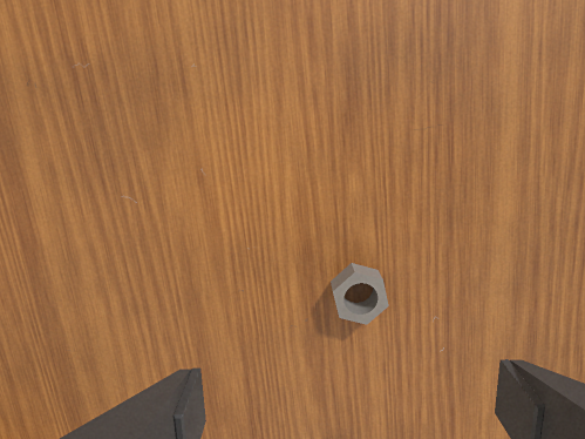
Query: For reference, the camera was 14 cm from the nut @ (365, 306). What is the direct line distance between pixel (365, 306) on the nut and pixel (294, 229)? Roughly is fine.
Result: 3 cm
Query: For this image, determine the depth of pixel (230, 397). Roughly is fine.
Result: 15 cm
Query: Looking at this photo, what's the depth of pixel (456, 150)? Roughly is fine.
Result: 13 cm
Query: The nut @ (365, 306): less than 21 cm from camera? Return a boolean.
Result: true
